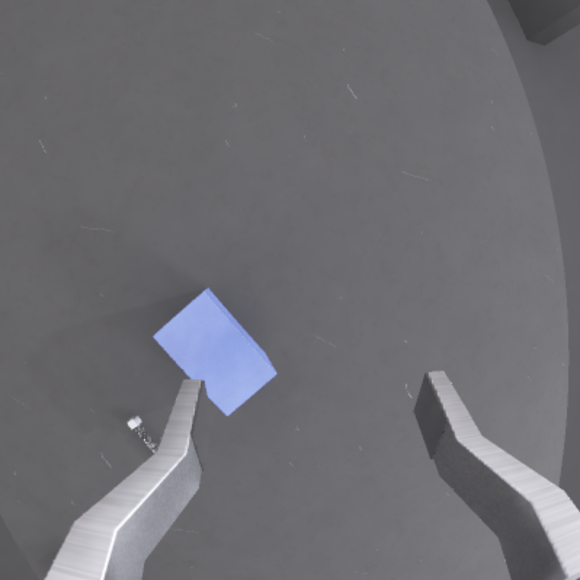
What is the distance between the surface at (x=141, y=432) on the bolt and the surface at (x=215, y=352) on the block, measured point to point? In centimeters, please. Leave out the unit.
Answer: 13.5
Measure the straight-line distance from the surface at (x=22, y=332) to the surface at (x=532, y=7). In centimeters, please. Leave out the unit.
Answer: 229.6
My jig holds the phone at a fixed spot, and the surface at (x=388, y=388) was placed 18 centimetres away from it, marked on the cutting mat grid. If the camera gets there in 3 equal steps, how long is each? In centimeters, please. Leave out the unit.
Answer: 6
